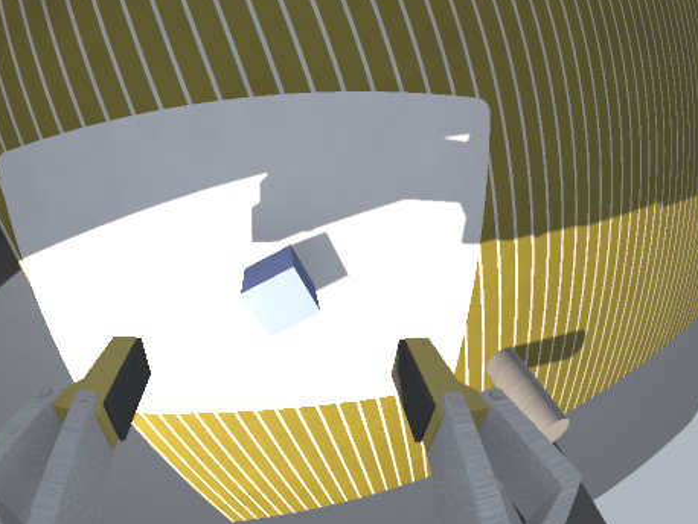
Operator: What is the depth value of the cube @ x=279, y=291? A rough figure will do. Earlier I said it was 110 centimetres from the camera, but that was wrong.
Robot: 17 centimetres
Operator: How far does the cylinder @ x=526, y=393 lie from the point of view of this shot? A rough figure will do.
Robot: 22 centimetres
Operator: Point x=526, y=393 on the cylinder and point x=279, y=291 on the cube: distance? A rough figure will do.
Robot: 19 centimetres
